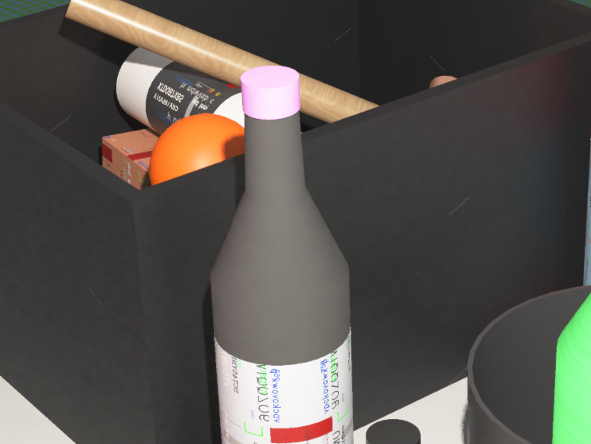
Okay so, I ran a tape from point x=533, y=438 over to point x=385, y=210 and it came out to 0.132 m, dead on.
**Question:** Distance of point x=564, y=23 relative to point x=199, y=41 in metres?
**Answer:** 0.194 m

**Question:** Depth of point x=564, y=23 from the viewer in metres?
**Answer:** 0.861 m

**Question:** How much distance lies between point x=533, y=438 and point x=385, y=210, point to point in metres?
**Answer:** 0.132 m

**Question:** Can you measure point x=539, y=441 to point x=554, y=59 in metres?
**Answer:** 0.187 m

